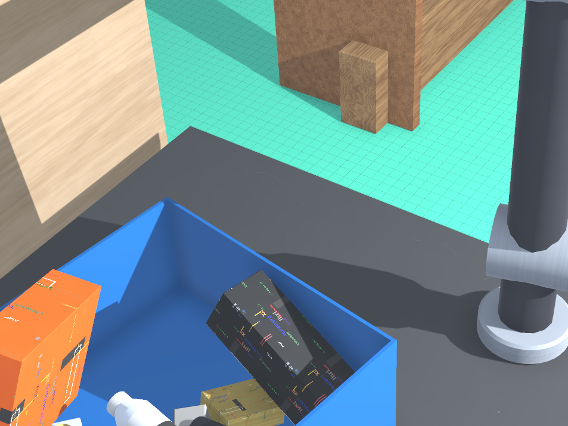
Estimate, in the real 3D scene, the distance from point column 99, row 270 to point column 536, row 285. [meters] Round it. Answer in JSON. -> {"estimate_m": 0.6}
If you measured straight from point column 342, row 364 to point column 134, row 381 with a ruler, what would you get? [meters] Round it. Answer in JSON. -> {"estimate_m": 0.3}
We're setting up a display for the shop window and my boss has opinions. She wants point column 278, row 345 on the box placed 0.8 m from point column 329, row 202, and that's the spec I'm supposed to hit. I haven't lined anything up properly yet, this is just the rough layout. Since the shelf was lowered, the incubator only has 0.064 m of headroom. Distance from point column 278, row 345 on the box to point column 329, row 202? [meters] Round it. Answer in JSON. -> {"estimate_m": 0.4}
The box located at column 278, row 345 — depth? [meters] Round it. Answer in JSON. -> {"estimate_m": 1.2}
